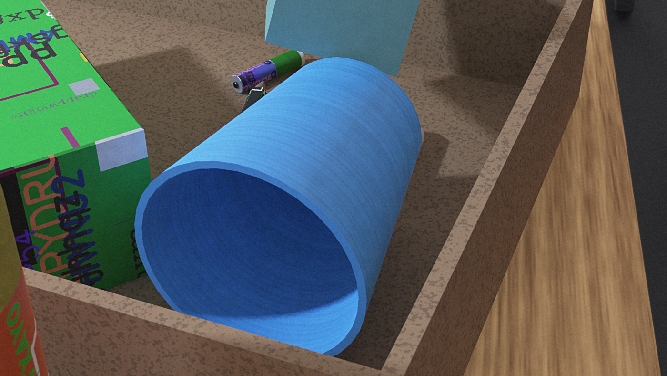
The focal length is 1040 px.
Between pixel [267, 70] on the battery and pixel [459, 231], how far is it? It's about 23.9 cm.
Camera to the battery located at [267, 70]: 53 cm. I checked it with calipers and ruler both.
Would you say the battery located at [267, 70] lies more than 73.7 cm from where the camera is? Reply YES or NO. NO
